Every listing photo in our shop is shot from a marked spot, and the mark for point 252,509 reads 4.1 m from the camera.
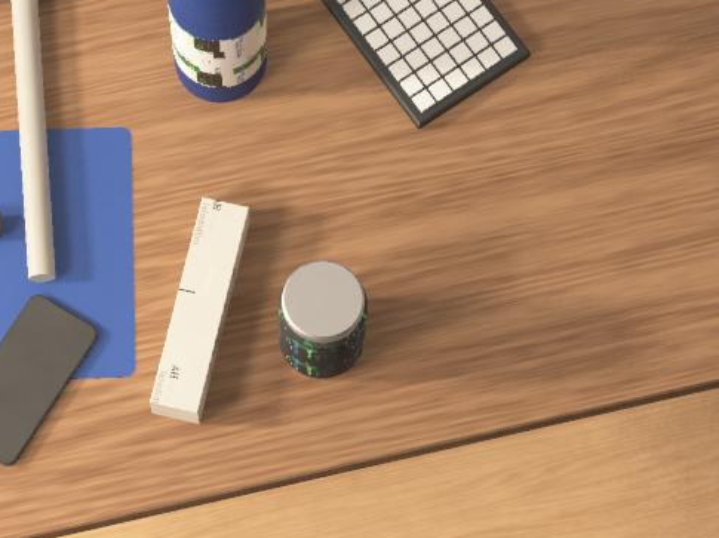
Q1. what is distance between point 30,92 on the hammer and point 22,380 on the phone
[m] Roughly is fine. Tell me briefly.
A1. 0.3 m

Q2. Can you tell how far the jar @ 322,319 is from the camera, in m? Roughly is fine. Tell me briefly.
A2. The depth is 2.9 m.

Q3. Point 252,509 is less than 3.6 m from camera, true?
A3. no

